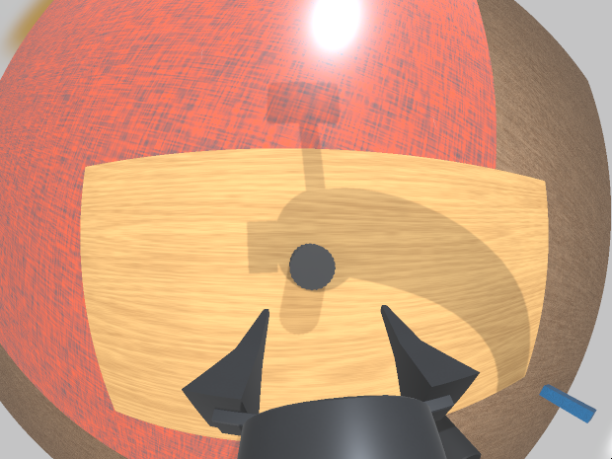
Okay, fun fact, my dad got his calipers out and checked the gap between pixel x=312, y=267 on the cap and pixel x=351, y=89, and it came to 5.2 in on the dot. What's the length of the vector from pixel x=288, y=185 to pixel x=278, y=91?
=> 2.8 in
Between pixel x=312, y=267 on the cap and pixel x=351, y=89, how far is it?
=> 5.2 in
